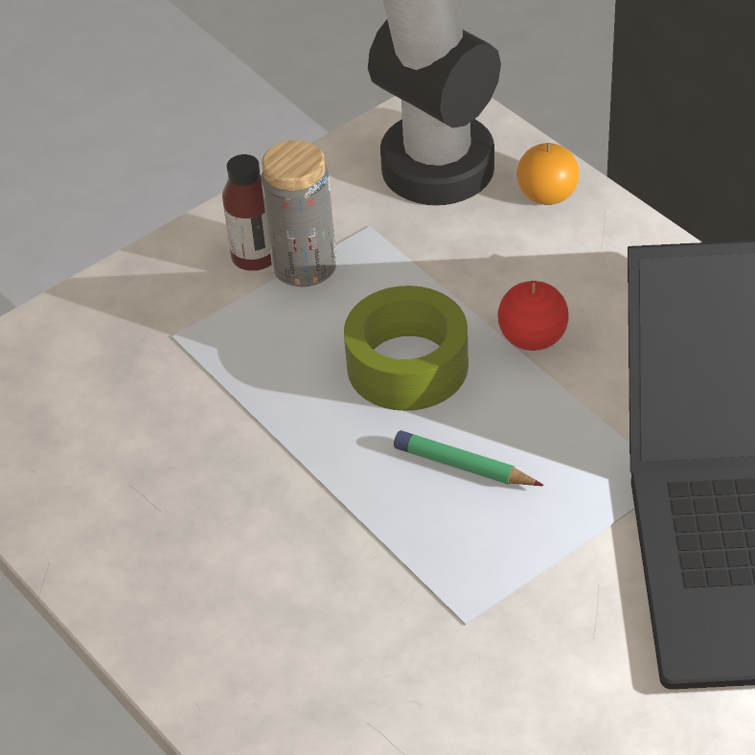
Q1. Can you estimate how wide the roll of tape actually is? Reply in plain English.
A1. Just about 0.11 m.

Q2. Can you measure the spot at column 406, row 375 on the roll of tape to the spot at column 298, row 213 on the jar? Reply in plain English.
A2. Estimated: 0.19 m.

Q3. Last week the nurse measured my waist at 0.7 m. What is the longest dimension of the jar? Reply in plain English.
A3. That's around 0.14 m.

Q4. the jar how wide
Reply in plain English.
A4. The jar: about 0.06 m.

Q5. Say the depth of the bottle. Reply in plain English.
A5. About 1.78 m from the camera.

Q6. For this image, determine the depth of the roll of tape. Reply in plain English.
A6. The depth is 1.67 m.

